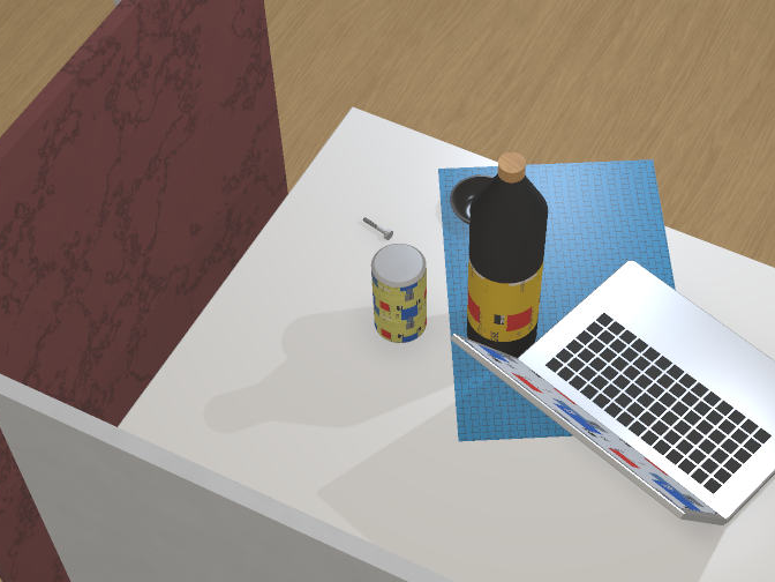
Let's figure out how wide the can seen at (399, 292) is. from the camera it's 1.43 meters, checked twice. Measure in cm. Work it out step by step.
Distance from the camera = 143.0 cm (given)
Edge pixels: (373, 293), (426, 293)
Apparent size = 426 − 373 = 53 px
Focal length ≈ 1520 px
Physical size = distance from the camera × apparent size / focal length = 143.0 × 53 / 1520 = 5.0 cm
